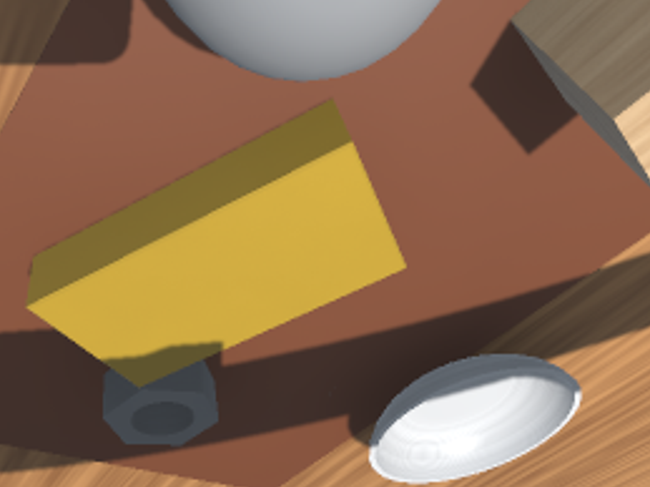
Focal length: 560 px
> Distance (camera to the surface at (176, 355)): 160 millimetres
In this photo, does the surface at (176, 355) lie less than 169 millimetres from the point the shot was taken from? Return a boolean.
true
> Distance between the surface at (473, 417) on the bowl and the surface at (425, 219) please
~133 millimetres
